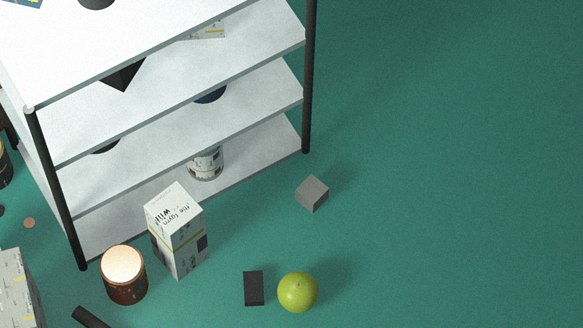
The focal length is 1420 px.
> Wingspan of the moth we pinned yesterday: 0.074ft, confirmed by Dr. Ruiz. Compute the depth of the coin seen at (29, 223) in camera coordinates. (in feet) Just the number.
8.2
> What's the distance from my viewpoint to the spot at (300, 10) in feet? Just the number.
8.8
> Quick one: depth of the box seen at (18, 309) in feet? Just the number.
7.2
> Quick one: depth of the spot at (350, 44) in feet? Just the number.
8.7
